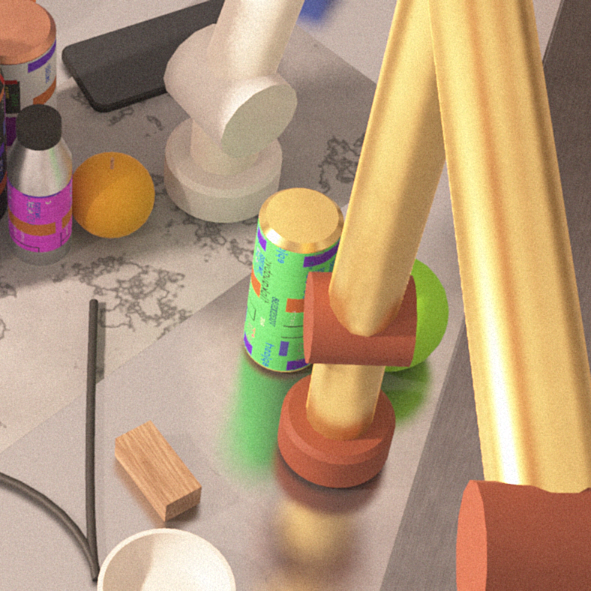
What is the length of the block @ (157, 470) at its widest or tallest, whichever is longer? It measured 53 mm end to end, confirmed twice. 53 mm.
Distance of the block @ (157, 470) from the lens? 984 mm.
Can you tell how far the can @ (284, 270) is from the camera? 971 mm.
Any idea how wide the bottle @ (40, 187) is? 36 mm.
